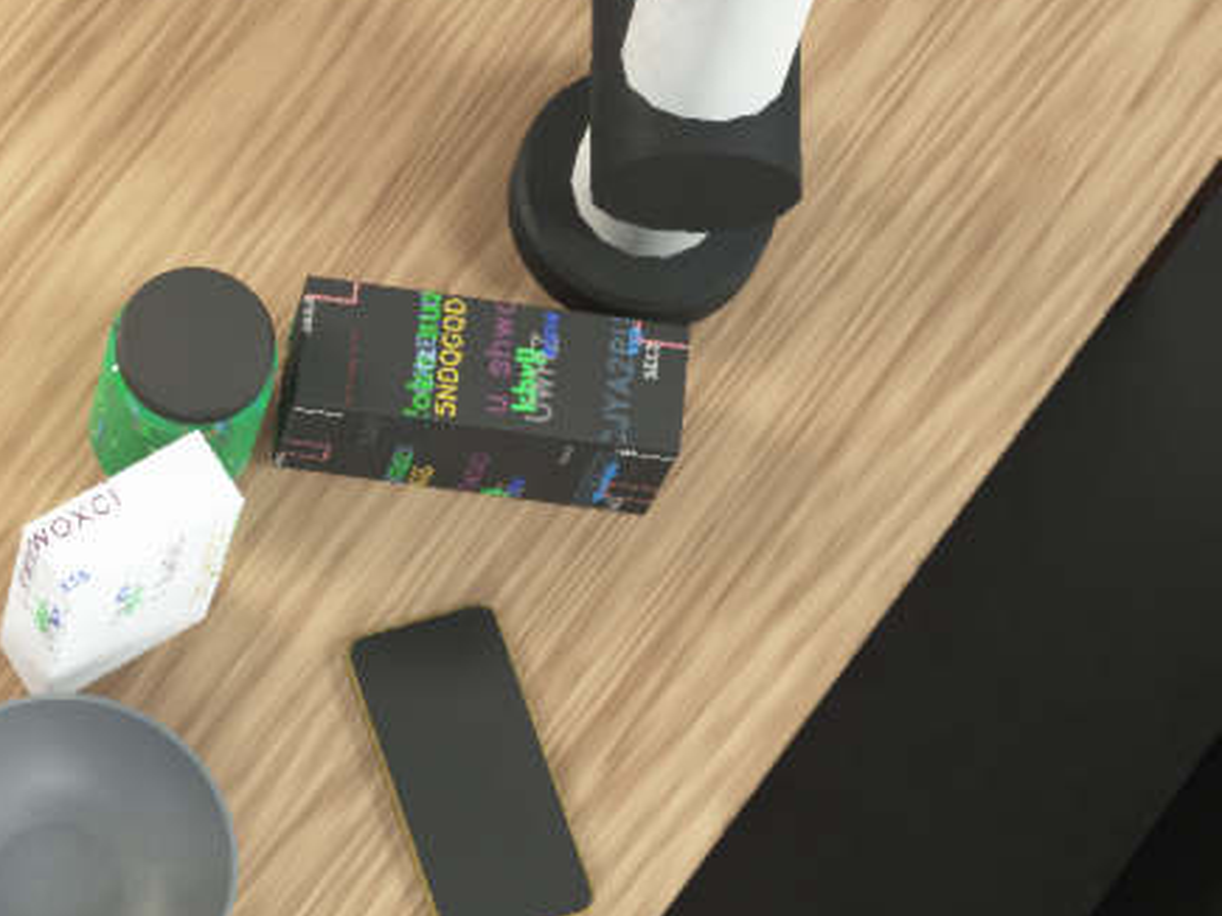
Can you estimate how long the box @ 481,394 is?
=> approximately 0.18 m
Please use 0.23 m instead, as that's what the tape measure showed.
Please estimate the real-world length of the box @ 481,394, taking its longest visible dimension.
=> 0.23 m
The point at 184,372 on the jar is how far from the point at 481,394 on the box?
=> approximately 0.18 m
